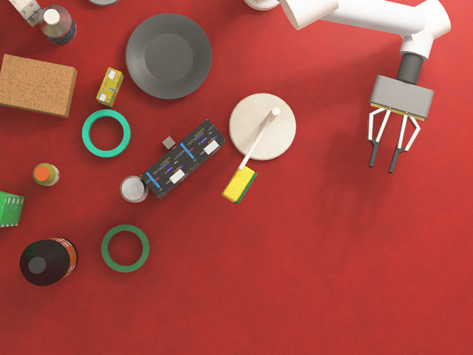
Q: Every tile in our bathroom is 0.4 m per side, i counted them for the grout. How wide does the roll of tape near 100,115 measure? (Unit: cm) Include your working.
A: Depth ≈ 219.8 cm
Endpoints: (82, 133), (130, 133)
Size in the image = 130 − 82 = 48 px
Focal length ≈ 1030 px
Actual size = depth × size in the image / focal length = 219.8 × 48 / 1030 = 10.2 cm
